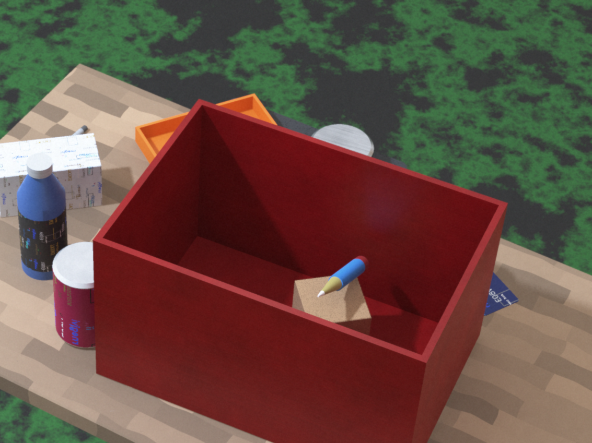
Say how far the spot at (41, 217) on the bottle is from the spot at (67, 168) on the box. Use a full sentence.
Between the spot at (41, 217) on the bottle and the spot at (67, 168) on the box, the distance is 0.13m.
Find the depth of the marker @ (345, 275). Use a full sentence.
Relative to the camera, the marker @ (345, 275) sits at a depth of 1.95m.
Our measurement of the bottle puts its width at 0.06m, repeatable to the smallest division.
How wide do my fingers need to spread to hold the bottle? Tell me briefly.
Width-wise, the bottle comes in at 0.06m.
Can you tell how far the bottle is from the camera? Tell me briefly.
The distance between the lens and the bottle is 2.15m.
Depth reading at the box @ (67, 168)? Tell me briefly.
The distance from the camera to the box @ (67, 168) is 2.28m.
